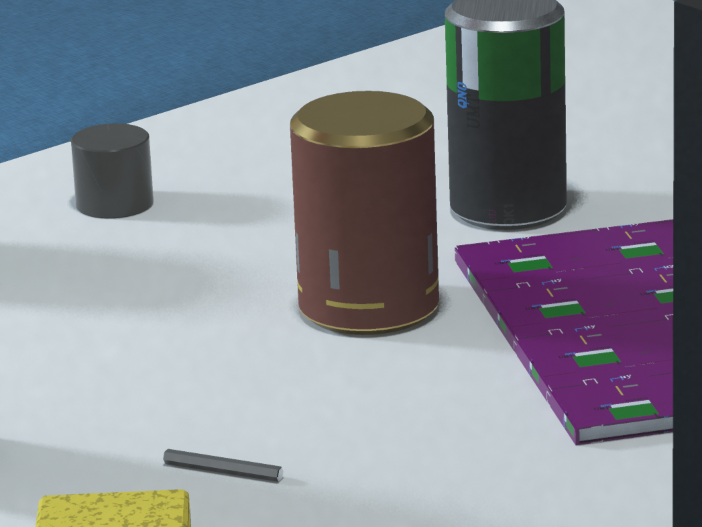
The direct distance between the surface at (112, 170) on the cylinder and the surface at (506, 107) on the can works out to 0.23 meters.
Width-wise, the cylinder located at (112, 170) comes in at 0.04 meters.
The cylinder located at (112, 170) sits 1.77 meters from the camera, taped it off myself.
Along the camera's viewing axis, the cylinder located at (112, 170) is 1.77 meters out.
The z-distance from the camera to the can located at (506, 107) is 1.72 meters.
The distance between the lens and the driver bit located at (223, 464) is 1.48 meters.
